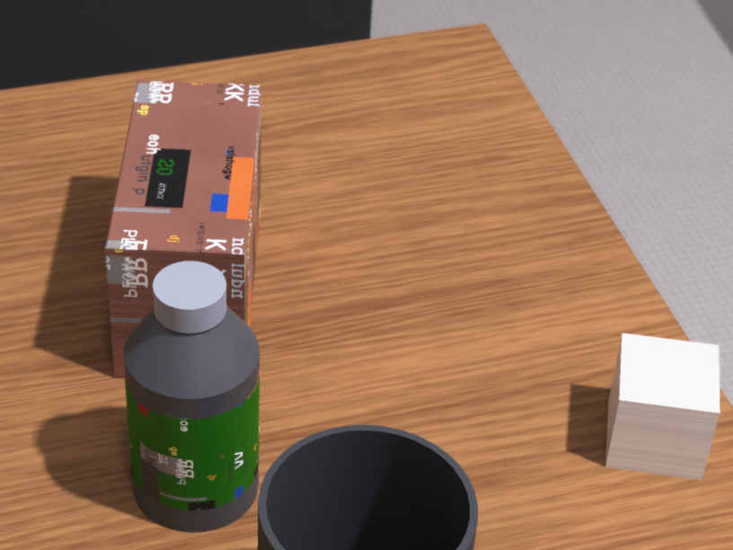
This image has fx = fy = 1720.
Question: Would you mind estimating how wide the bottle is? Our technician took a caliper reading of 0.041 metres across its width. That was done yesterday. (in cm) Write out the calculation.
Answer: True size ≈ 4.1 cm (given)
There's nothing to calculate: the width is 4.1 cm.
